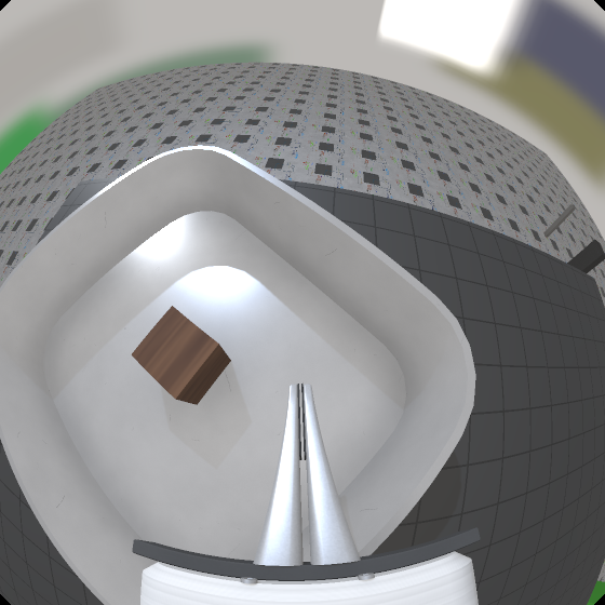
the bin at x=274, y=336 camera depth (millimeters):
207
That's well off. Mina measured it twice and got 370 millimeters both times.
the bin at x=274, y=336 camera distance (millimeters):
370
